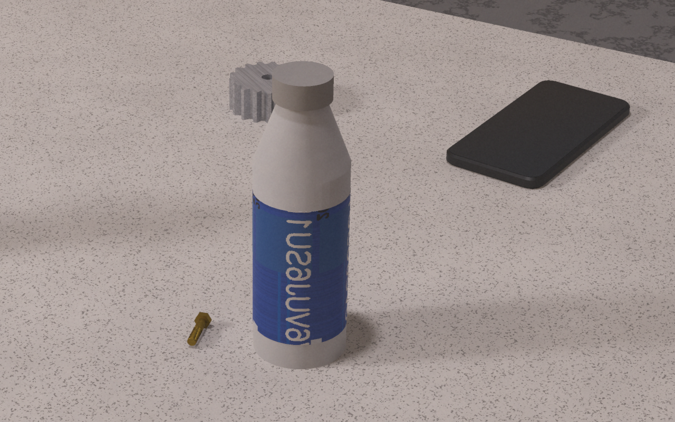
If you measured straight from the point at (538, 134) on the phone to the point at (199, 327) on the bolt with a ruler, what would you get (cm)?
around 31.4 cm

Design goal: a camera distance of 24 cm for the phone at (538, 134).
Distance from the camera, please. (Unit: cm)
around 107.7 cm

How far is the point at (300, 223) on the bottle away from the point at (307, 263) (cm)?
around 2.3 cm

